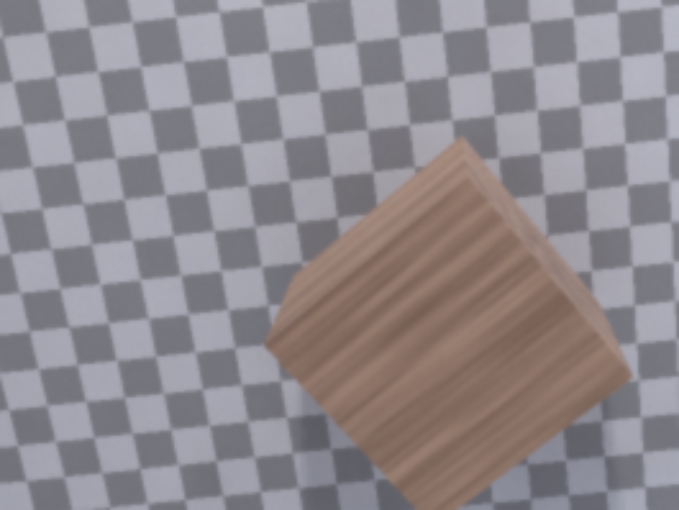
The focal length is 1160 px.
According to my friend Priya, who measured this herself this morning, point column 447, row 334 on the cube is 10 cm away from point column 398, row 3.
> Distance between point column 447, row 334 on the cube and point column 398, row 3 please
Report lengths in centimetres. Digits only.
10
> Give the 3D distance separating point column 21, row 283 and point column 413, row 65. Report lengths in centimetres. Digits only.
13.4
